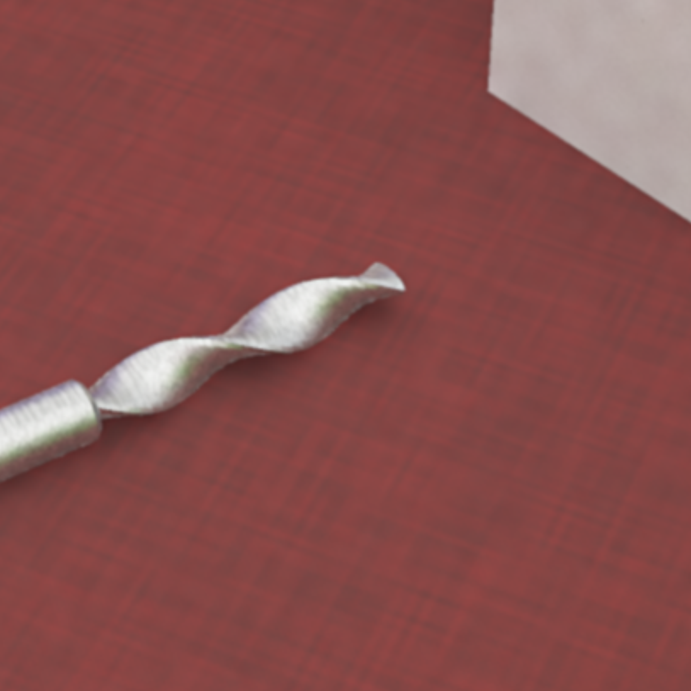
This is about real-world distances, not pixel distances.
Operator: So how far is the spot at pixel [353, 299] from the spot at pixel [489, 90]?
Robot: 7.1 centimetres
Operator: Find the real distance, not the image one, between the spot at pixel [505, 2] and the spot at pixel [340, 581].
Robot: 12.6 centimetres
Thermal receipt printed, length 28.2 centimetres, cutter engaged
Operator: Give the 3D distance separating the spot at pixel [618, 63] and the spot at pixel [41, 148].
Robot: 11.3 centimetres
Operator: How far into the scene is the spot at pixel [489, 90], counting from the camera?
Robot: 46.3 centimetres
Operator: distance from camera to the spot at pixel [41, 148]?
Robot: 45.1 centimetres
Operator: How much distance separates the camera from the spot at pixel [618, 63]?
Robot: 42.9 centimetres
